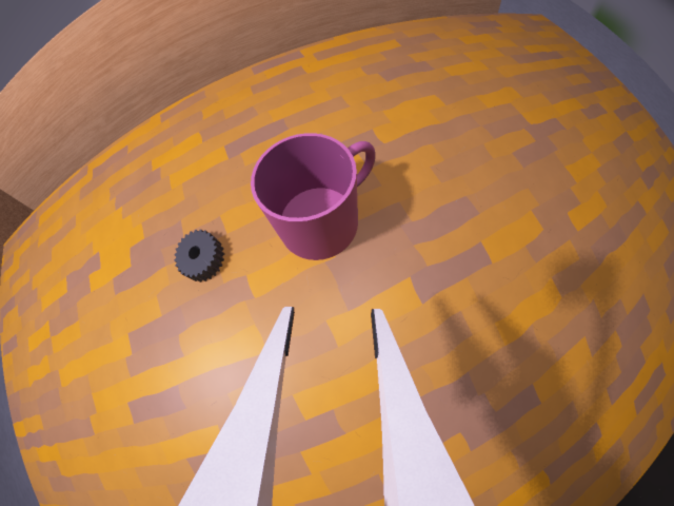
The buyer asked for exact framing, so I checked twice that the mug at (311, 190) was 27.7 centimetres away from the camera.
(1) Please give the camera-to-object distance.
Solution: 27.7 centimetres
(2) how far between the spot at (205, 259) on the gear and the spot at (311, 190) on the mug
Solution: 11.8 centimetres
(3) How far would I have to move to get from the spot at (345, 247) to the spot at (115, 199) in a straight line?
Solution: 31.1 centimetres
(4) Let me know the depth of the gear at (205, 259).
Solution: 24.5 centimetres
